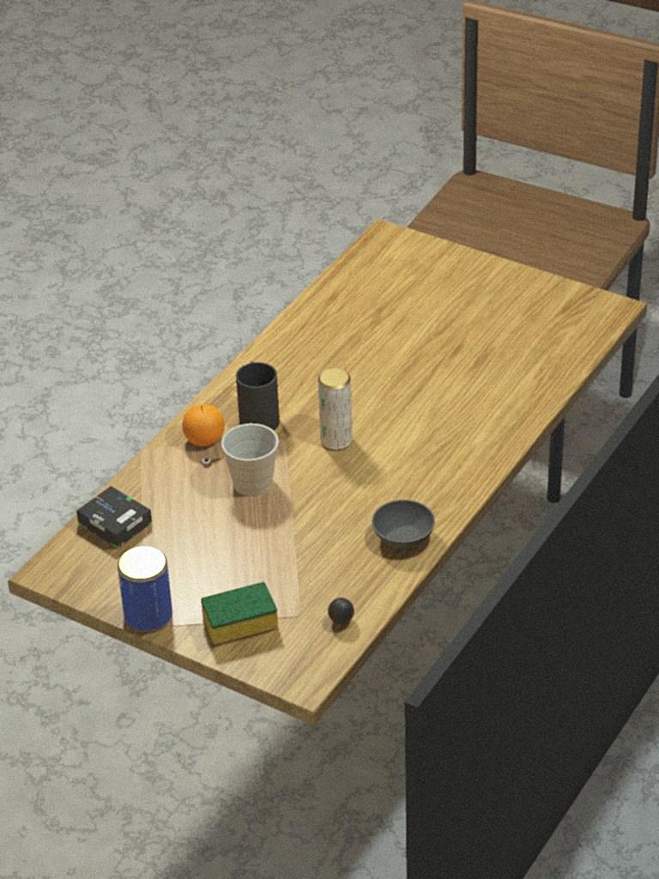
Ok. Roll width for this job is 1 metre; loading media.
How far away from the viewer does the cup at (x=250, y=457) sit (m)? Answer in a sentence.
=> The scene depth at the cup at (x=250, y=457) is 3.42 metres.
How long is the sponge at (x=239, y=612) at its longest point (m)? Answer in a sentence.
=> The true length of the sponge at (x=239, y=612), not its pixel size, is 0.11 metres.
